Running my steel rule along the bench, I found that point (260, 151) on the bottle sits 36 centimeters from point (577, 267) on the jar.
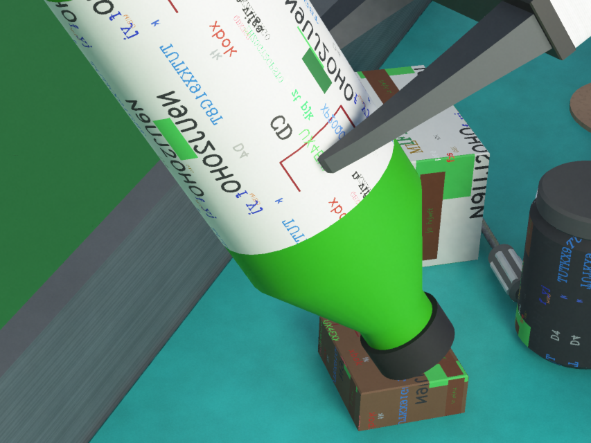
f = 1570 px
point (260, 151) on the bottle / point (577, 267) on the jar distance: 36 centimeters
